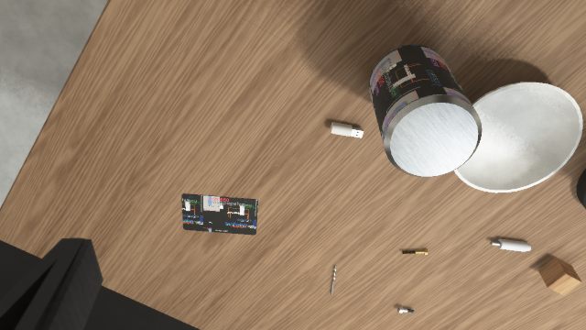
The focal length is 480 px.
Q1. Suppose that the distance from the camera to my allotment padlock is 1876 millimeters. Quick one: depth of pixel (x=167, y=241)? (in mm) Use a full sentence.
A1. The range from the camera to pixel (x=167, y=241) is 581 millimeters.

